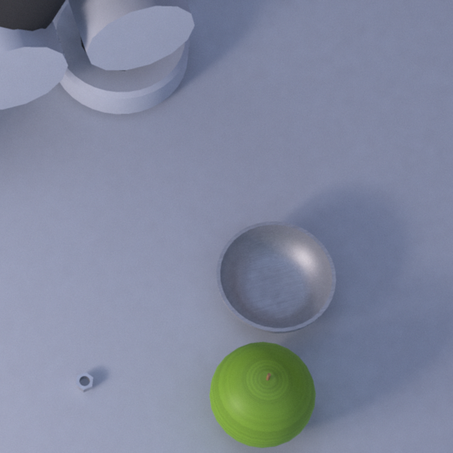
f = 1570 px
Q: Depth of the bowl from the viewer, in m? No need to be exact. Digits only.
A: 1.3
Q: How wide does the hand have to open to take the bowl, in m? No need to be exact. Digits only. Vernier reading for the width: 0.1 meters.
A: 0.1
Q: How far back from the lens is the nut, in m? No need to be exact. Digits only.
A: 1.3
